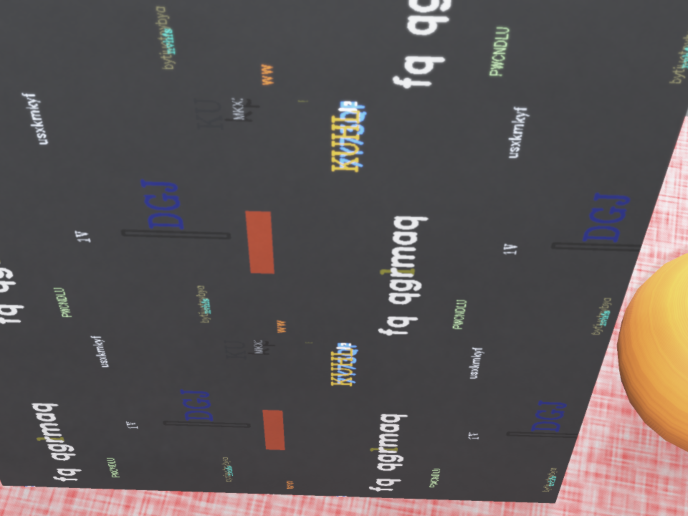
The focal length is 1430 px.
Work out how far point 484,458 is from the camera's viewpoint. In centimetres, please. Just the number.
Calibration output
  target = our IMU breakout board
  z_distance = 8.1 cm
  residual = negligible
47.6
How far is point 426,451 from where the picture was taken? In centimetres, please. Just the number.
47.3
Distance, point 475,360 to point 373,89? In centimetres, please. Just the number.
12.7
